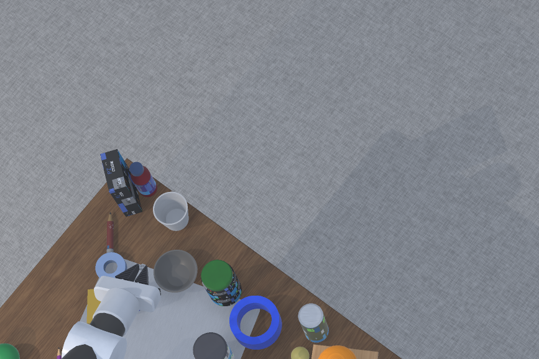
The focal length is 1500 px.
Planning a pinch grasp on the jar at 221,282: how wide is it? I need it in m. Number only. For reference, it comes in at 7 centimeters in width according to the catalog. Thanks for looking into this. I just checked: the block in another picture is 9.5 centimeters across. 0.07
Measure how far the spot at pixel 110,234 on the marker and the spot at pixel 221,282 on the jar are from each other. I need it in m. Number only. 0.33
